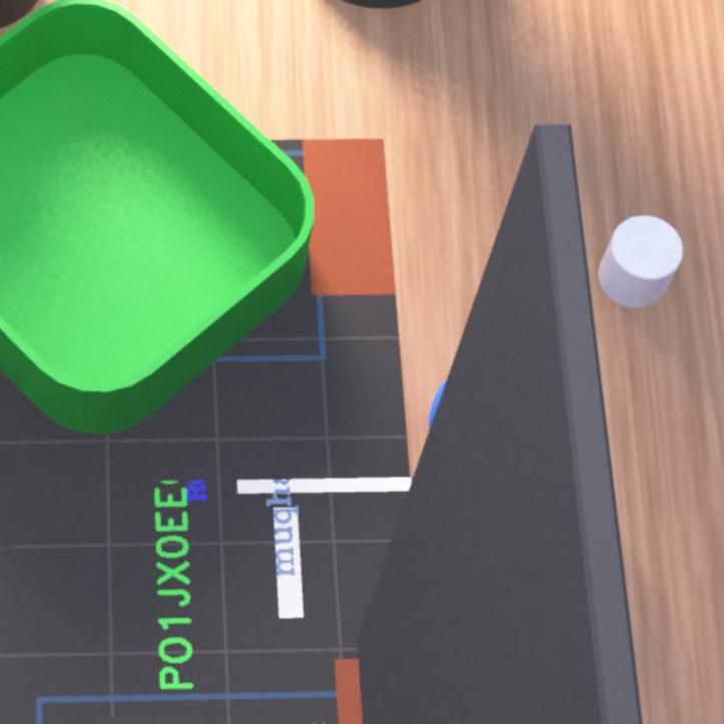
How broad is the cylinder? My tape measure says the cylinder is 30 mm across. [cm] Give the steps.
Physical size = 3.0 cm (your figure)
Answer: 3.0 cm
